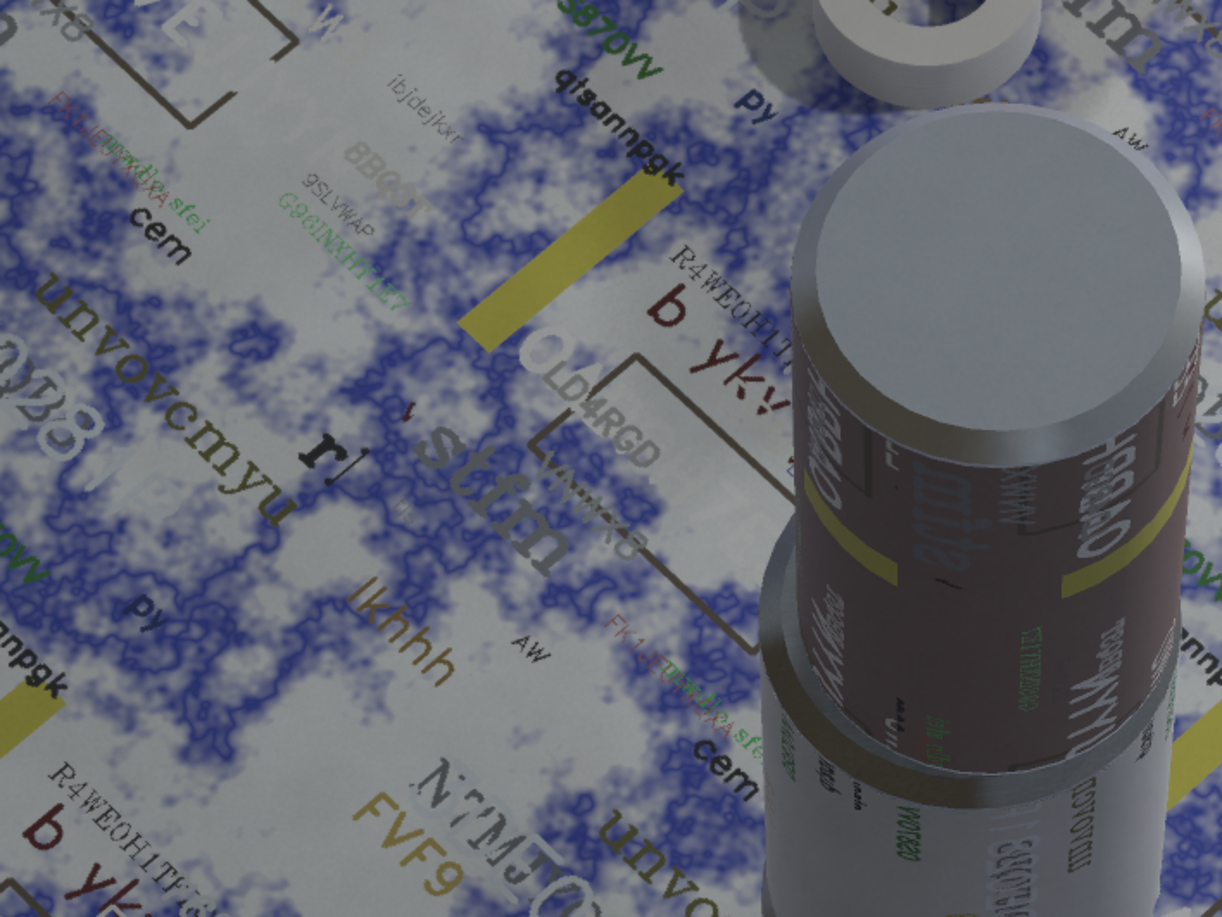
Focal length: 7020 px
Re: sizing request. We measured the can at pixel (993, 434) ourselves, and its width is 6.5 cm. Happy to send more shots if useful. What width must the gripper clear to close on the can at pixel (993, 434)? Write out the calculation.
True size ≈ 6.5 cm, as given
There's nothing to calculate: the width is 6.5 cm.
